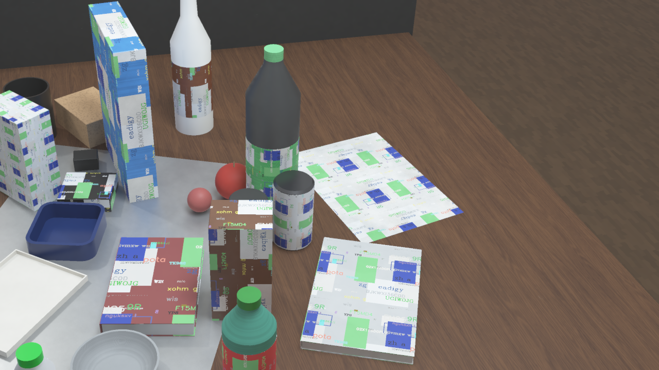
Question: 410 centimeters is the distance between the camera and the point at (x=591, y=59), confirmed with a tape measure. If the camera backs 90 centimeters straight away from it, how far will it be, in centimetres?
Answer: 500 centimeters

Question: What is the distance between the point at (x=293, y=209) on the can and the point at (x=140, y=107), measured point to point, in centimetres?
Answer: 36.6 centimeters

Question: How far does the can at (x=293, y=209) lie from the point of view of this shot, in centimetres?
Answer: 153.1 centimeters

